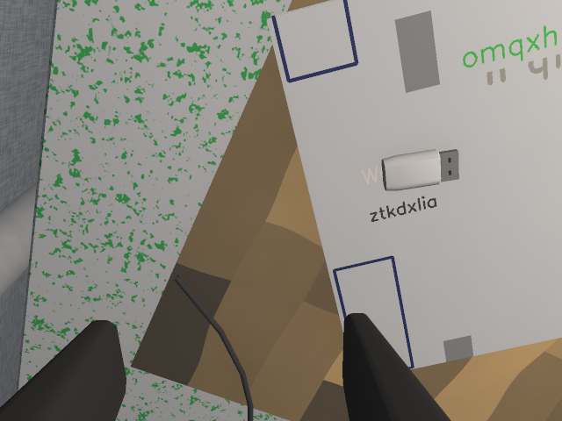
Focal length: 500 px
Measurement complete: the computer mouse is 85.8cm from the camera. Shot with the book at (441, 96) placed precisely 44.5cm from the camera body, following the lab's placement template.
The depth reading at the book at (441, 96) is 44.5cm.
